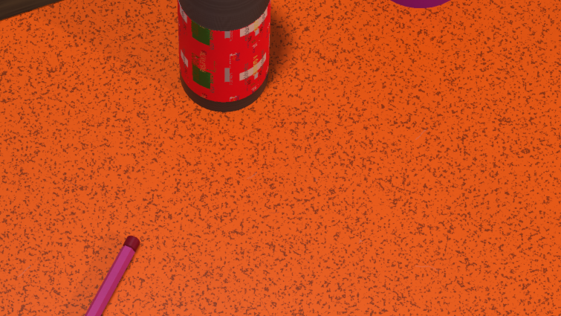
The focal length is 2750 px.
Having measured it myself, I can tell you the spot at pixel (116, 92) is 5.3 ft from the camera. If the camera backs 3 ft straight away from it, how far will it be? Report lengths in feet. 8.3
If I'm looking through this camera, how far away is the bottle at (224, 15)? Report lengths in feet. 5
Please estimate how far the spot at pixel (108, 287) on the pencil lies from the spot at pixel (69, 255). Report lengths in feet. 0.1
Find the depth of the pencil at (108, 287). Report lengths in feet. 5.1
